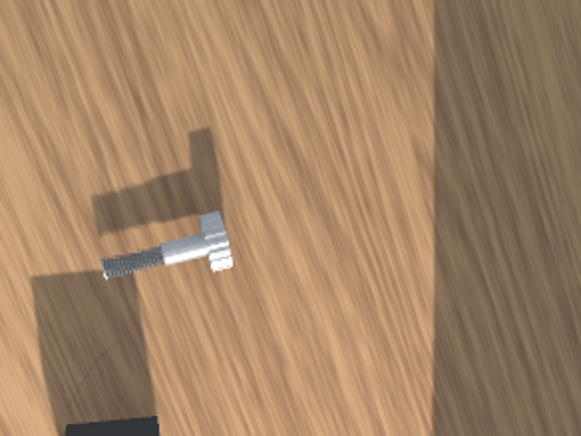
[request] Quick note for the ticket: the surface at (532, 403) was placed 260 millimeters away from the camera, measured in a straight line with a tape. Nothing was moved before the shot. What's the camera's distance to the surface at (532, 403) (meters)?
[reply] Depth: 0.26 meters.
